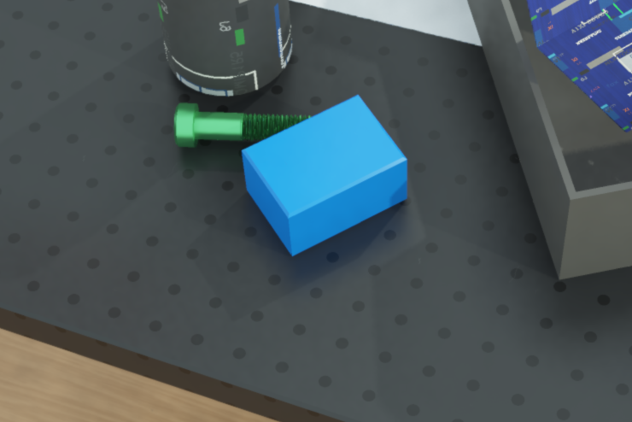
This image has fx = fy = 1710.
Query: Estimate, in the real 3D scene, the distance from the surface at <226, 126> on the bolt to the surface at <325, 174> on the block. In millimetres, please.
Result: Somewhere around 78 millimetres.
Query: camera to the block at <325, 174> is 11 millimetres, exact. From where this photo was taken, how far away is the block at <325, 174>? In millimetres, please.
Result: That 11 millimetres doesn't fit this picture. I'd estimate 911 millimetres.
